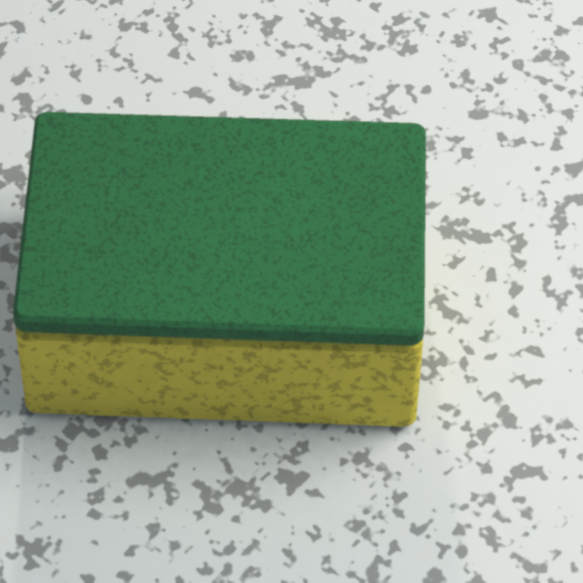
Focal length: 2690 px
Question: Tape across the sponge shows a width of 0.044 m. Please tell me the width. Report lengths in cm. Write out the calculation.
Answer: Real span = 4.4 cm, as given
So the width is 4.4 cm.
